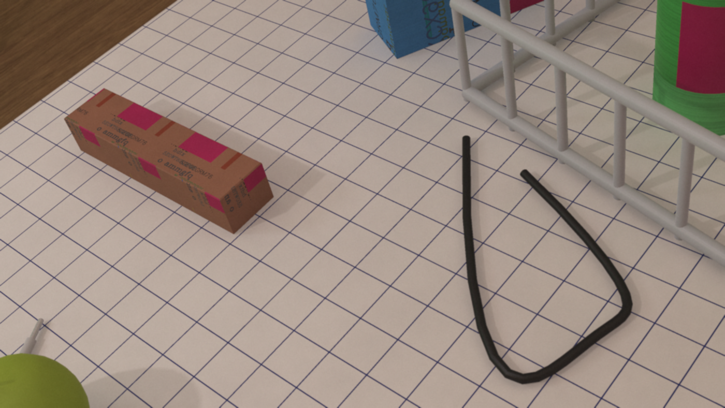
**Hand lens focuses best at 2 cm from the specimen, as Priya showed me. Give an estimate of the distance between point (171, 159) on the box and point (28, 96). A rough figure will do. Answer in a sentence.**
The Euclidean distance from point (171, 159) on the box to point (28, 96) measures 169 cm.

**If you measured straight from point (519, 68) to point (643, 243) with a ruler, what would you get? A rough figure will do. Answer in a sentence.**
From point (519, 68) to point (643, 243) it is 21 cm.

